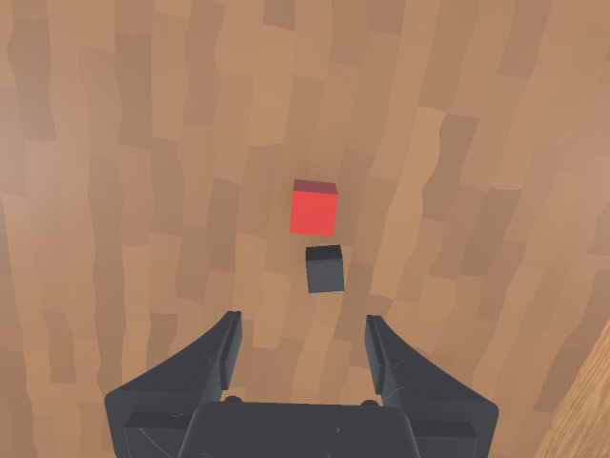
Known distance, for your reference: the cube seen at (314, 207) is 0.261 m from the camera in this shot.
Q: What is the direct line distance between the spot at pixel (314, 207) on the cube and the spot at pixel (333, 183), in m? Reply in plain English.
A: 0.033 m
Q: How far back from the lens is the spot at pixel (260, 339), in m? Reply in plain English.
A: Depth: 0.34 m.
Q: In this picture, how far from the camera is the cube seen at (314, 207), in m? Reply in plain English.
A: The depth is 0.261 m.
